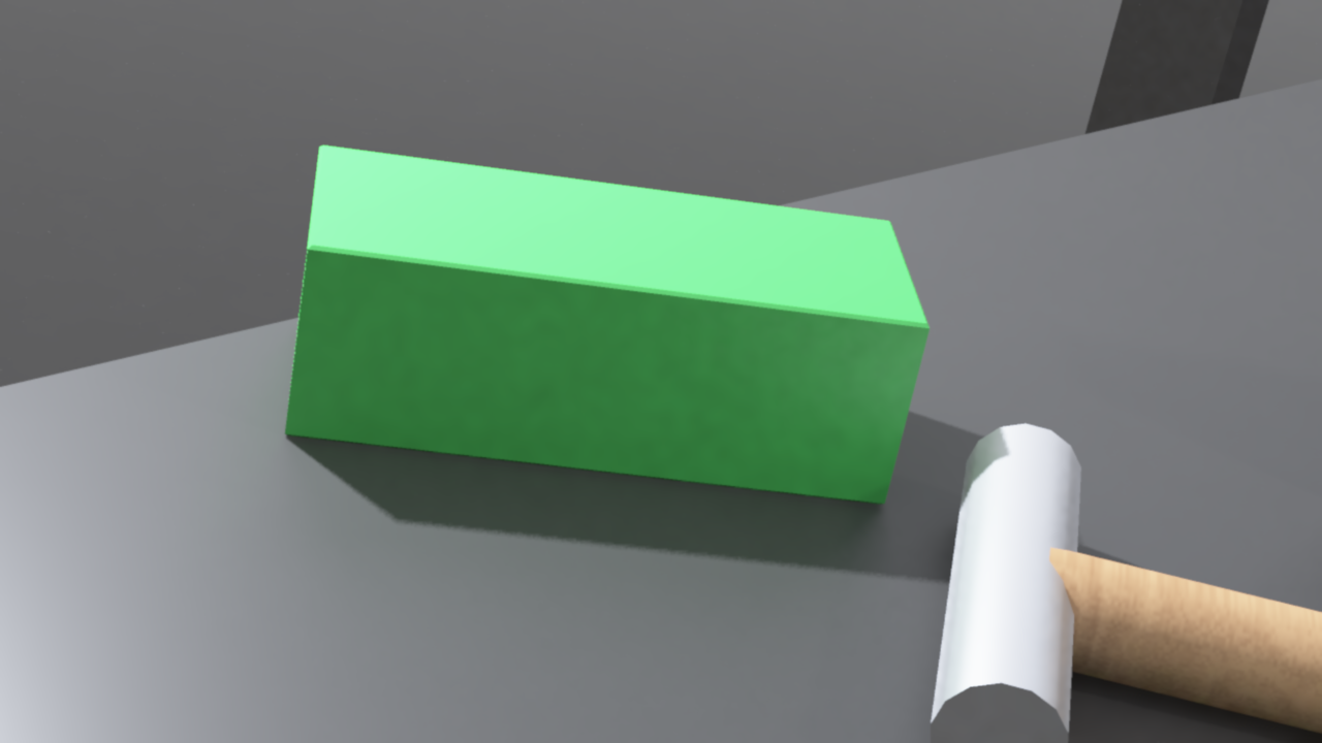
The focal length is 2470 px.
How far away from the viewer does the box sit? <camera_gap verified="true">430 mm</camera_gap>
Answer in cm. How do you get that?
Distance from the camera = 43.0 cm (as stated)
No estimate is needed, so the answer is 43.0 cm.
